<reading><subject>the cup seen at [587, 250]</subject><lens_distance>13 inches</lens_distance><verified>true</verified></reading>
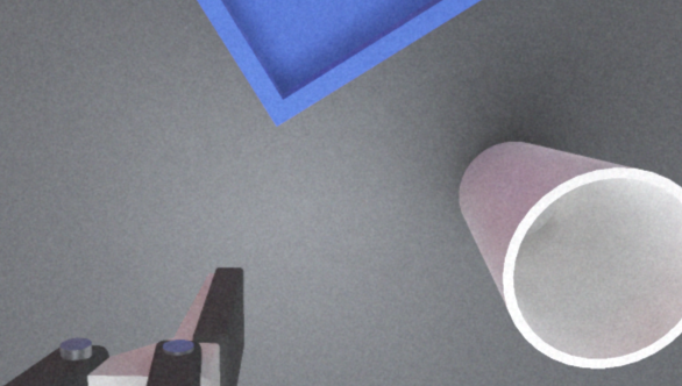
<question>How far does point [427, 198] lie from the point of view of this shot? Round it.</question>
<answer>It's 14 inches away.</answer>
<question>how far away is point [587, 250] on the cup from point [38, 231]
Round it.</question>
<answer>I get 10 inches.</answer>
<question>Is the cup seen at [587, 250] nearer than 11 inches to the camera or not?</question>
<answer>no</answer>
